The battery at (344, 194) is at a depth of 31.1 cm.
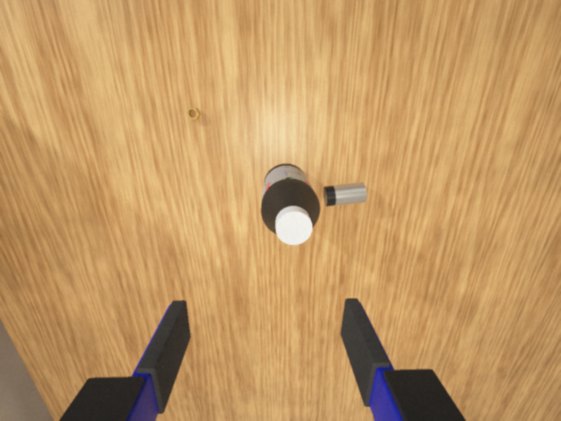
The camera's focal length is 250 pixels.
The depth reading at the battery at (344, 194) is 31.1 cm.
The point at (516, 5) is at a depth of 26.8 cm.
